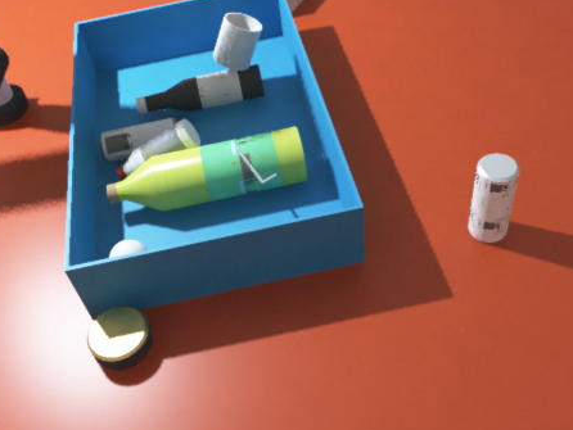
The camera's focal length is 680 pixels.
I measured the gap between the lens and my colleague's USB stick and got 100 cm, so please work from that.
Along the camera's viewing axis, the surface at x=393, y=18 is 137 cm out.
